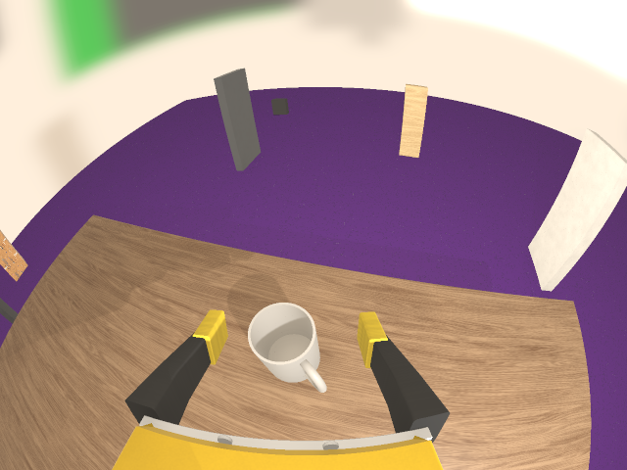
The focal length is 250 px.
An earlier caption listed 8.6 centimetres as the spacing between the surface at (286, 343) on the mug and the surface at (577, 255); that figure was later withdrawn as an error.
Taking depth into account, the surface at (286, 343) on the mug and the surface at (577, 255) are 139.7 centimetres apart.
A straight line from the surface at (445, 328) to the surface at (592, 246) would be 212.8 centimetres long.
